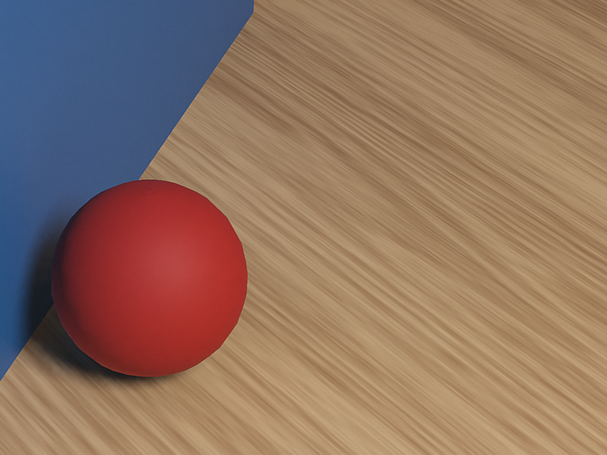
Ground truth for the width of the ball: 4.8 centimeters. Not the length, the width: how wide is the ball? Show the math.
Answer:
Real size ~ 4.8 cm (from the question)
There's nothing to calculate: the width is 4.8 cm.
